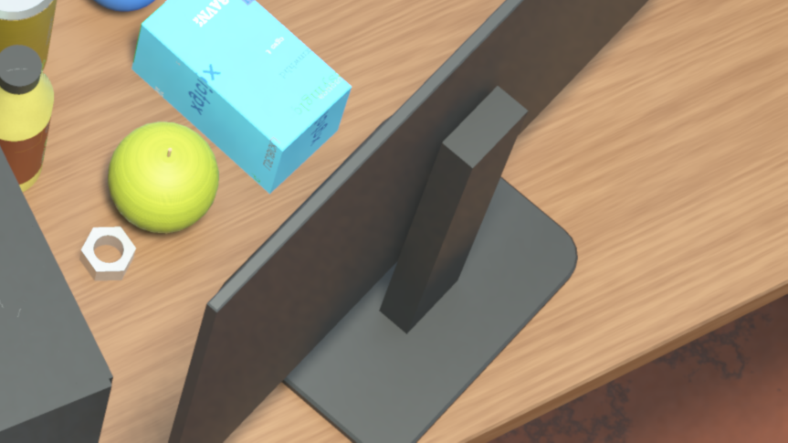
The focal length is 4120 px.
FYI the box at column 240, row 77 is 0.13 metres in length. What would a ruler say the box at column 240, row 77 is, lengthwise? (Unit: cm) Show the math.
Physical size = 13.0 cm (as stated)
No estimate is needed, so the answer is 13.0 cm.
